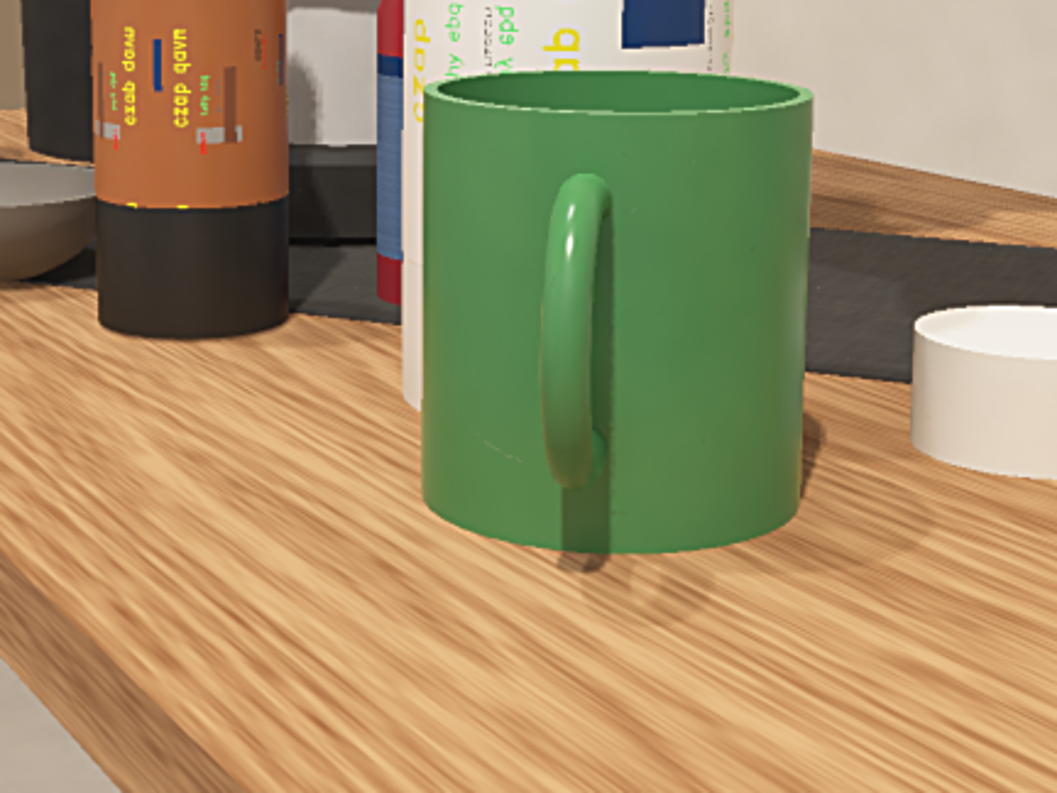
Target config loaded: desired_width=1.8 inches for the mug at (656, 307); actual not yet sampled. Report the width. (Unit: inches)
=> 3.3 inches
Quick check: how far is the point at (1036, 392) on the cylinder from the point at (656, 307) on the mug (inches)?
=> 4.6 inches
